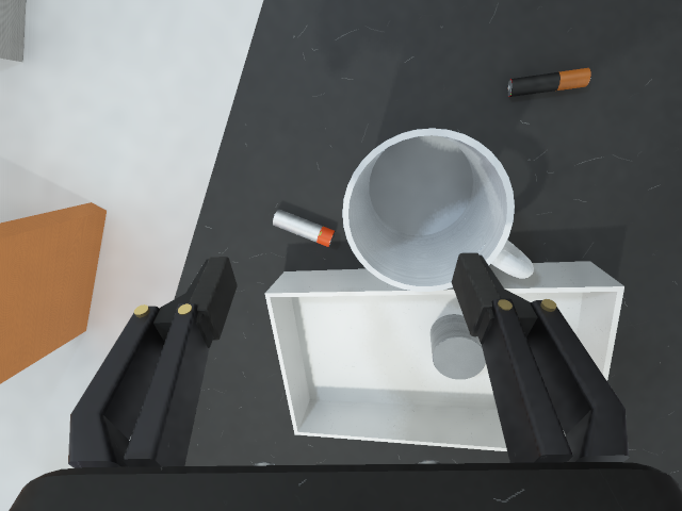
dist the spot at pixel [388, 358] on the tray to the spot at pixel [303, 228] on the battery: 14.4 cm
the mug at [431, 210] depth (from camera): 25.2 cm
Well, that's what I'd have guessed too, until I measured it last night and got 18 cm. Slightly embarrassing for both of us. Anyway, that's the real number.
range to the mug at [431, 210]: 18 cm
